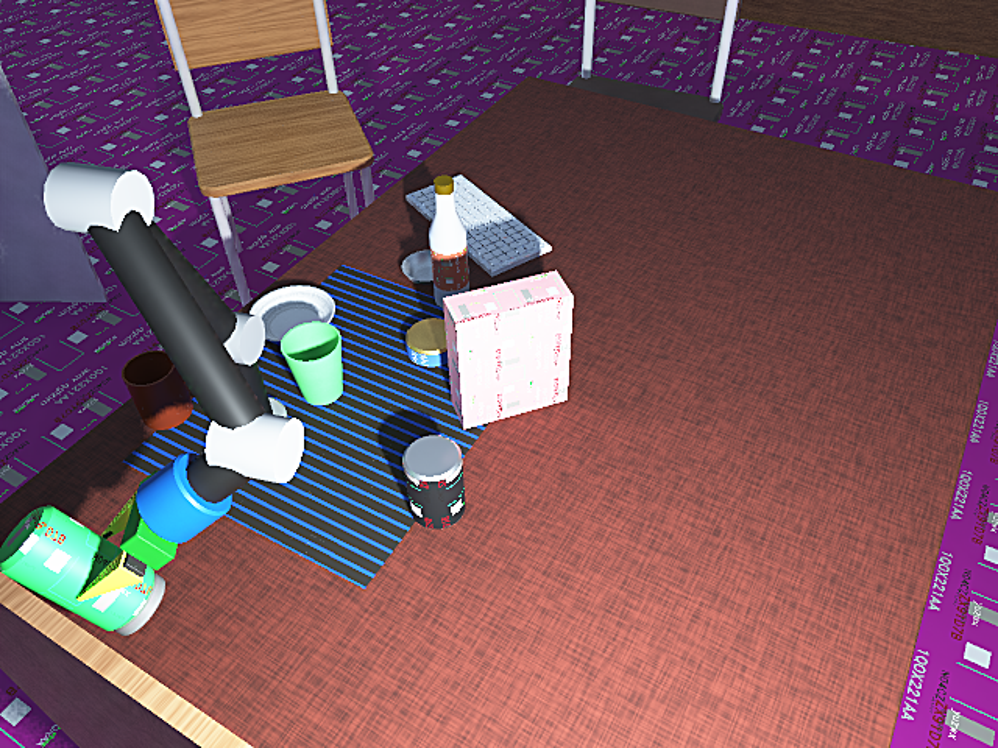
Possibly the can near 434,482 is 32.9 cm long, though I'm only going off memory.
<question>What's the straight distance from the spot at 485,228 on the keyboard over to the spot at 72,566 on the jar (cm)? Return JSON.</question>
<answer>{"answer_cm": 93}</answer>
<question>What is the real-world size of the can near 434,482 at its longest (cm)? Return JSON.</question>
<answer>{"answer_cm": 12.3}</answer>
